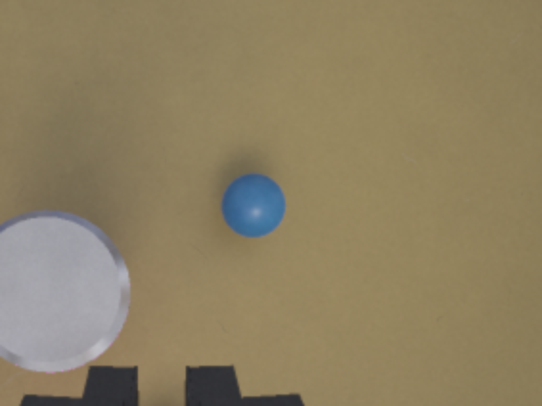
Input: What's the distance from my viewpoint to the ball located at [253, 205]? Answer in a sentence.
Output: That's 33 cm.
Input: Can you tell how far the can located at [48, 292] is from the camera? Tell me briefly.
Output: 20.5 cm, roughly.
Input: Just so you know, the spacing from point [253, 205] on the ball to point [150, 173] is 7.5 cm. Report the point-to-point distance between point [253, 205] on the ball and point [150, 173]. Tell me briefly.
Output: 7.5 cm
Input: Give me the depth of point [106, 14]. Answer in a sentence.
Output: It's 37.8 cm away.
